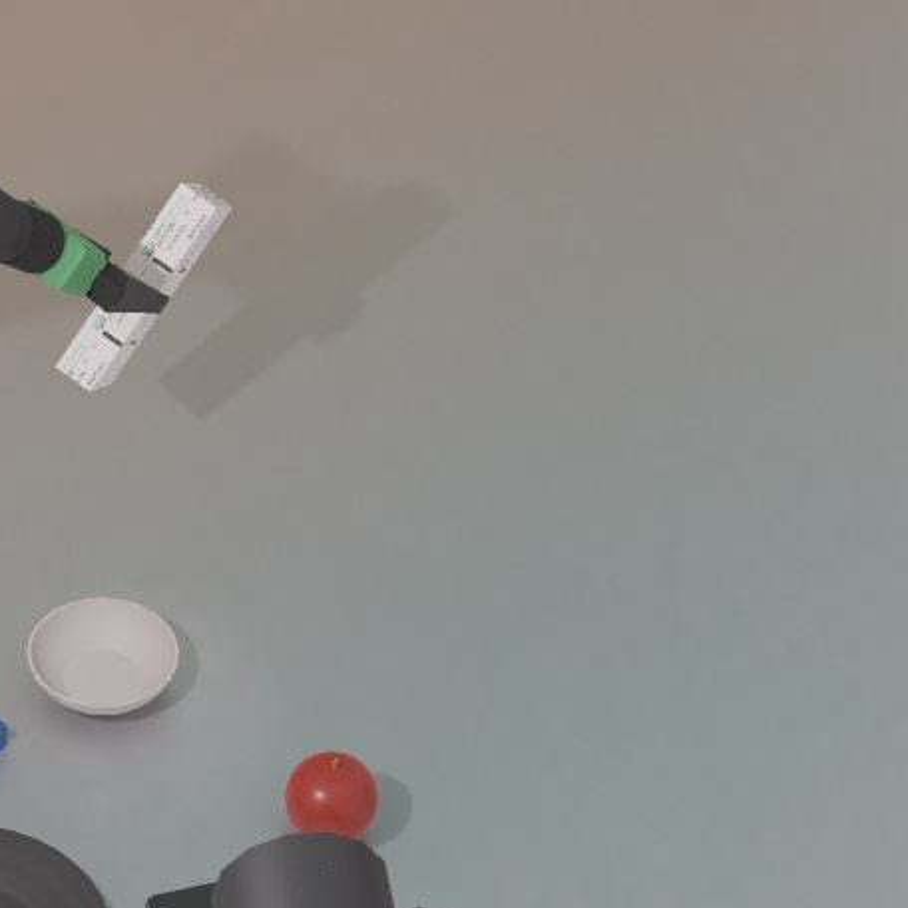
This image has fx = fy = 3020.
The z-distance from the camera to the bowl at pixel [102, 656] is 2.5 meters.
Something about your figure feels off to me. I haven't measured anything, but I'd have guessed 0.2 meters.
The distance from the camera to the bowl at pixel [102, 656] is 2.5 meters.
